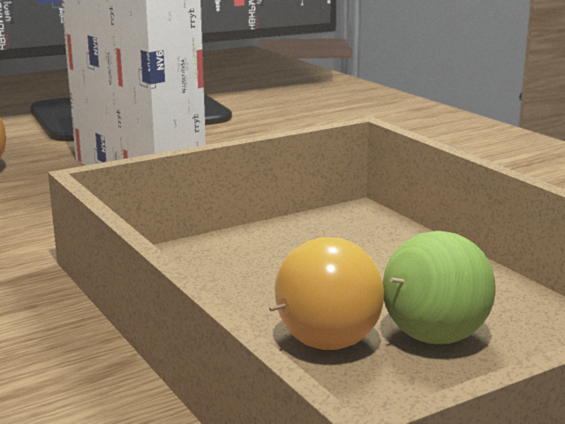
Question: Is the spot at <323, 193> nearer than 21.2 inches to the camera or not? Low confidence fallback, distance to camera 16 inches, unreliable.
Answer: No.

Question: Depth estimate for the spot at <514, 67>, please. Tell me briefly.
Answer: Looks like 147.5 inches.

